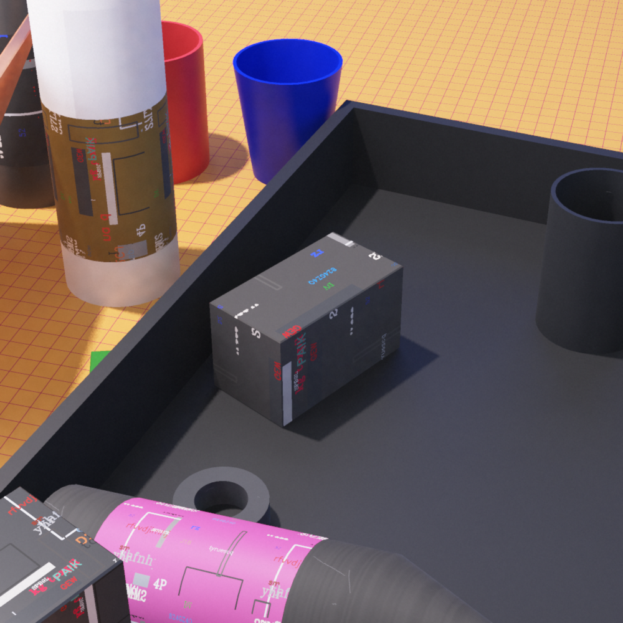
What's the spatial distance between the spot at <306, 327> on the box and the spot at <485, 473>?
14.5 centimetres
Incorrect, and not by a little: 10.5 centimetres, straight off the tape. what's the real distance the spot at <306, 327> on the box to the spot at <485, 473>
10.5 centimetres
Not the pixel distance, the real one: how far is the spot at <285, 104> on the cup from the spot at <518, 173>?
14.2 centimetres
